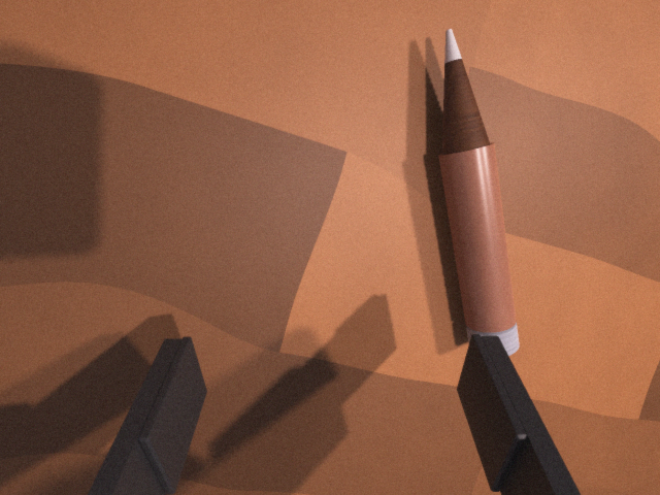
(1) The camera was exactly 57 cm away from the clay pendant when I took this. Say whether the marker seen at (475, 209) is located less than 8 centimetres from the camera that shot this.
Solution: No
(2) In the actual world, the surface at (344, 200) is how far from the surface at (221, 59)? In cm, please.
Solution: Roughly 5.4 centimetres
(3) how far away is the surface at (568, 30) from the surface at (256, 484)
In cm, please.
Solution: Roughly 19.4 centimetres
